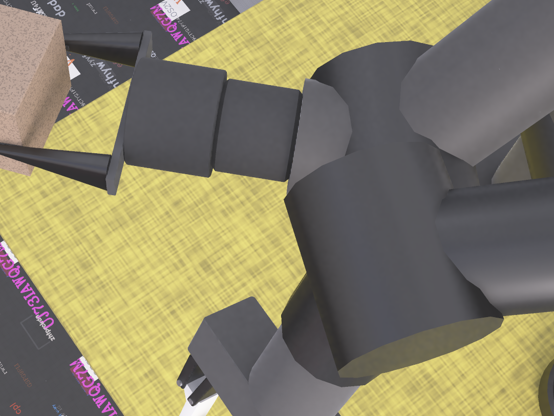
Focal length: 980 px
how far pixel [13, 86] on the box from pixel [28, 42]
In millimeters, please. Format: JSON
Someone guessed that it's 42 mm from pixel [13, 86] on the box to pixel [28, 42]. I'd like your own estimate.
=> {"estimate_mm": 38}
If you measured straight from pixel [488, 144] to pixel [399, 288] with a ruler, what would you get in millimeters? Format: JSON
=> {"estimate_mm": 238}
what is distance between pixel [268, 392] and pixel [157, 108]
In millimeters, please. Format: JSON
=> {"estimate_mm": 214}
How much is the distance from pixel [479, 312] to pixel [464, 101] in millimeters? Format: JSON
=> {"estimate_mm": 221}
